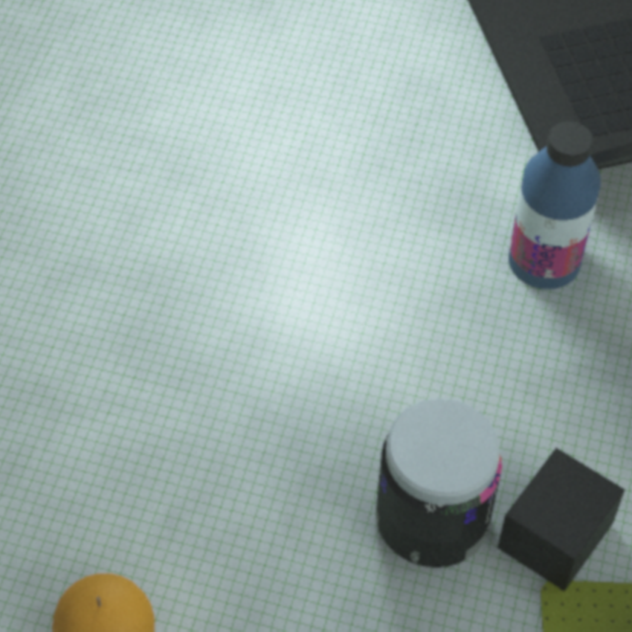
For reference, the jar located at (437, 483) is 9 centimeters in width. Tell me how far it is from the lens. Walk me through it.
Actual size: about 9.0 cm (from the question)
Endpoints: (379, 471), (496, 494)
Size in pixels = sqrt((496 - 379)^2 + (494 - 471)^2) = 119 px
Focal length: about 1680 px
Distance from the camera = focal length * actual size / size in pixels = 1680 * 9.0 / 119 = 127.1 cm
